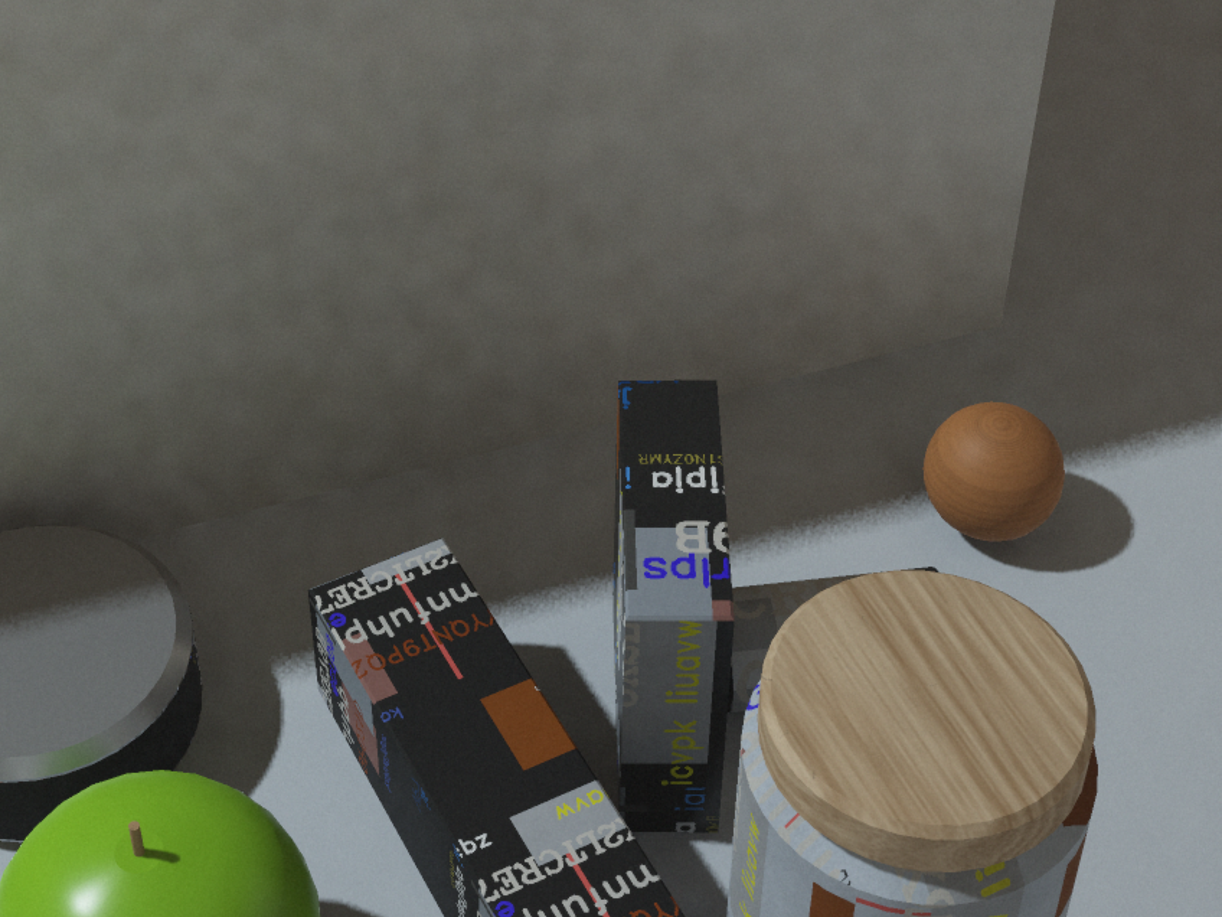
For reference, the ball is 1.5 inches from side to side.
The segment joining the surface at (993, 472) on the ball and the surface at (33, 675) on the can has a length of 10.3 inches.
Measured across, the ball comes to 1.5 inches.
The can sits 24.8 inches from the camera.
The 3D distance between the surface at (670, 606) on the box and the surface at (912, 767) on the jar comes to 4.1 inches.
